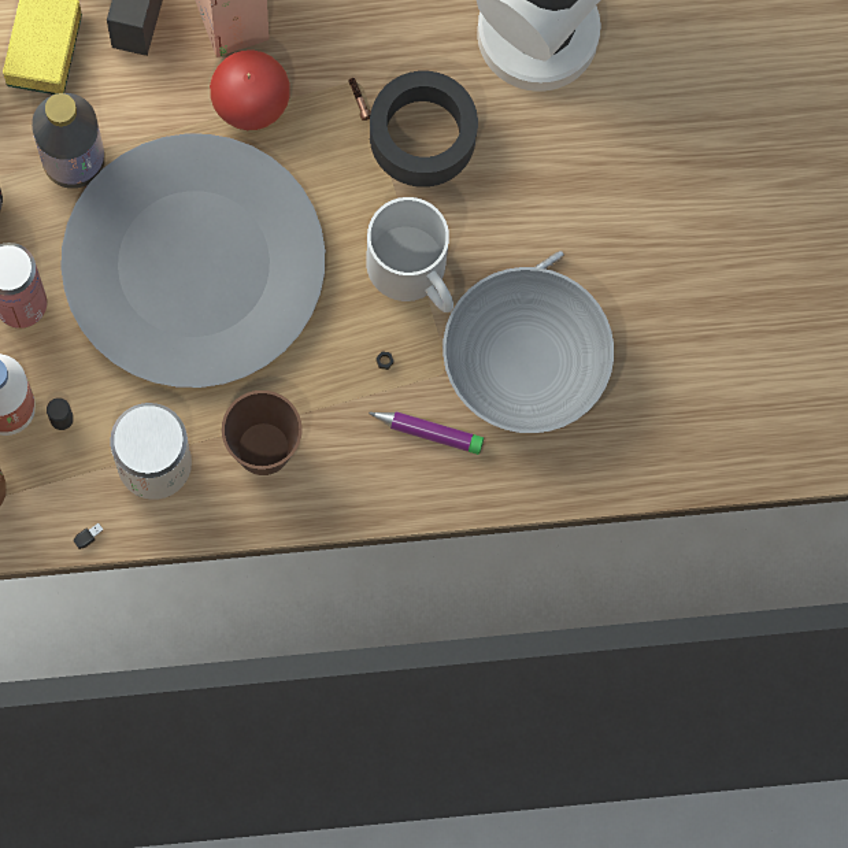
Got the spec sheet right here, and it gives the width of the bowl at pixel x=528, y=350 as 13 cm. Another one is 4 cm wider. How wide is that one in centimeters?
Going by the figure you gave, it's 17 cm.
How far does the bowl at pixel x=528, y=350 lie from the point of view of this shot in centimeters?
237 cm from the camera.
